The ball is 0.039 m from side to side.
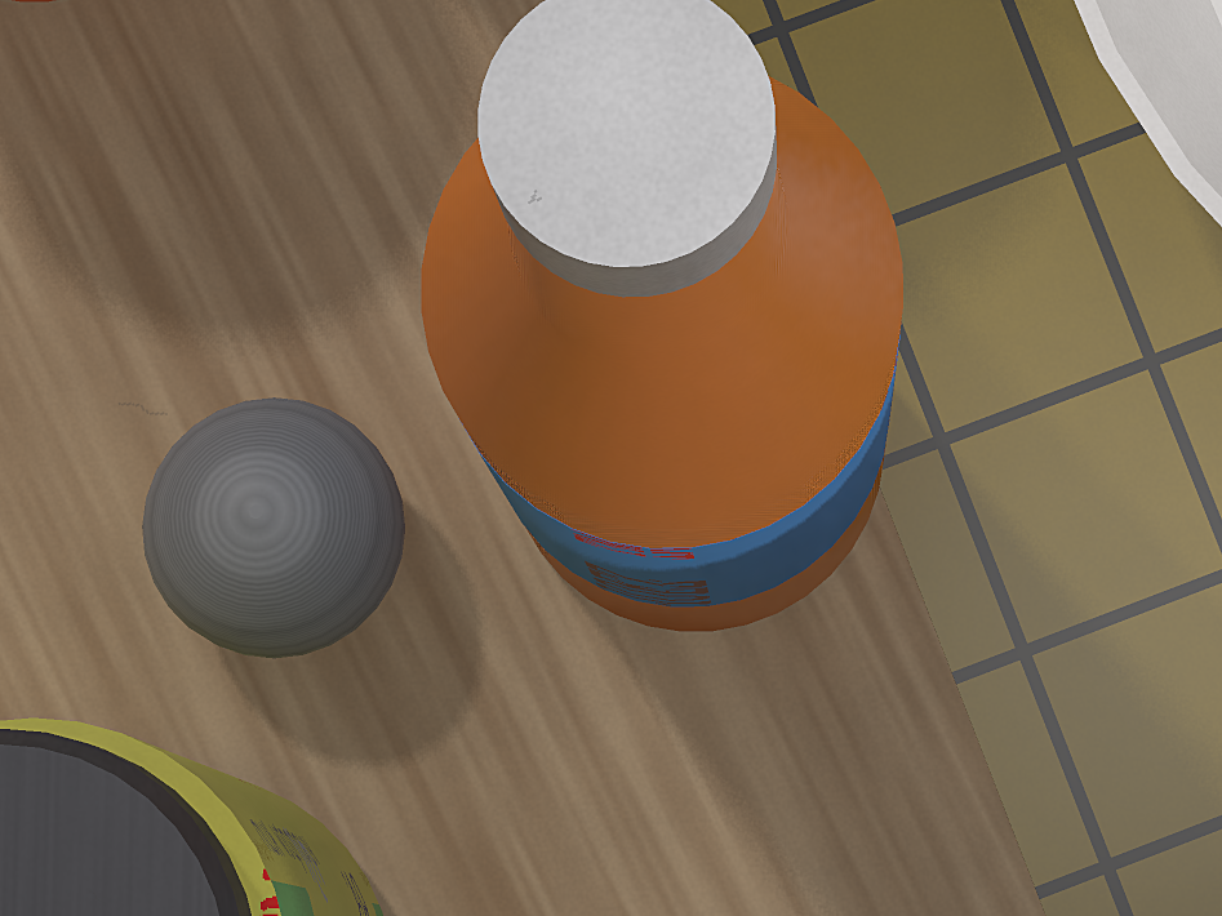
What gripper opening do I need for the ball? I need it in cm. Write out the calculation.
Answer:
Real size = 3.9 cm (from the question)
There's nothing to calculate: the width is 3.9 cm.
